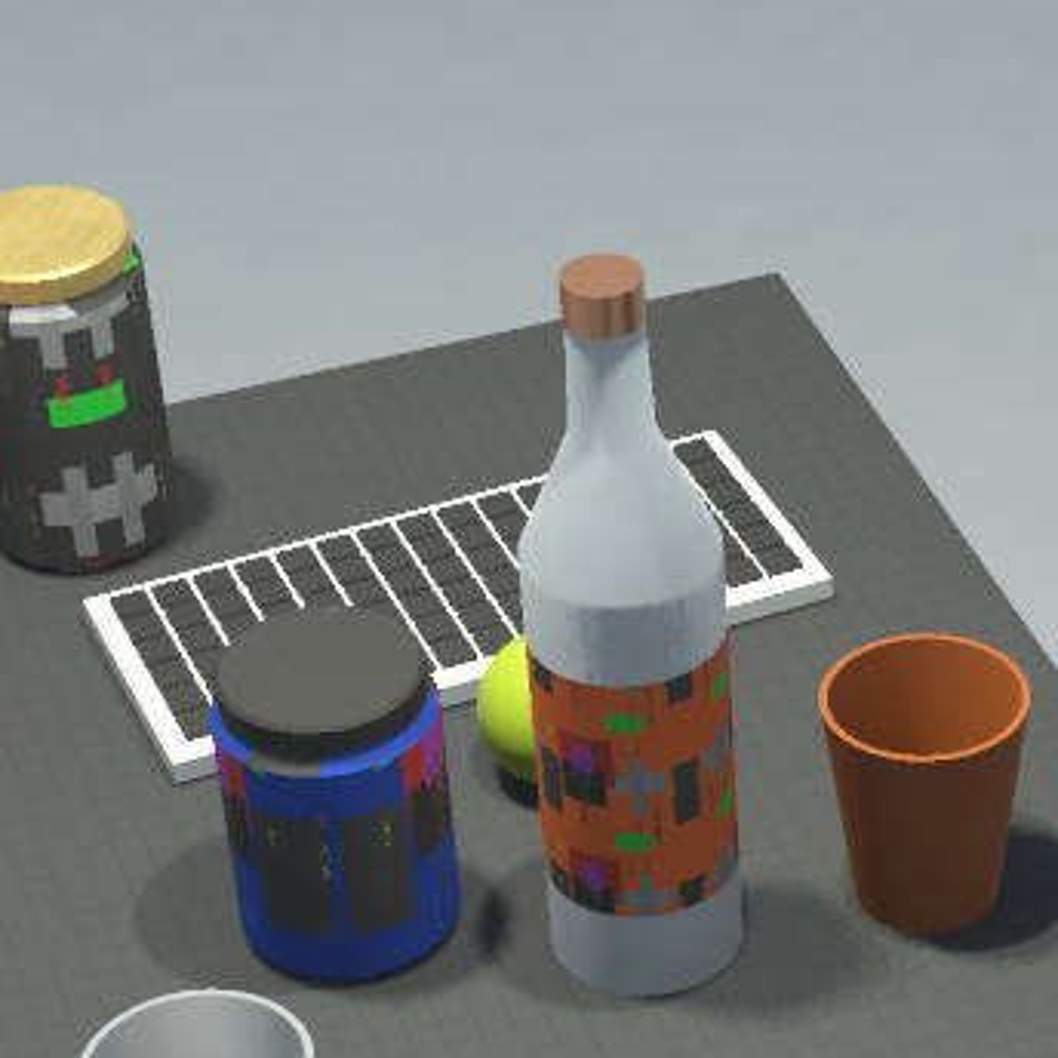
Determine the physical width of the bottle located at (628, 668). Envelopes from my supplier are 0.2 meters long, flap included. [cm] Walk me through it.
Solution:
Distance ≈ 152.8 cm
Edges: (527, 632), (723, 616)
Span in pixels = √((723 - 527)² + (632 - 616)²) = 197 px
Focal length ≈ 4150 px
Actual span = distance · span in pixels / focal length = 152.8 · 197 / 4150 = 7.3 cm
